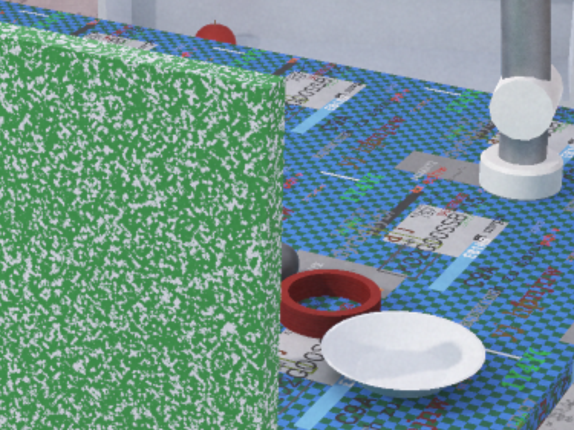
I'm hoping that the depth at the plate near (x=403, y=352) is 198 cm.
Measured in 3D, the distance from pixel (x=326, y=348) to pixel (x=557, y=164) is 46 cm.
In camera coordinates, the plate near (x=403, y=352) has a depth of 174 cm.
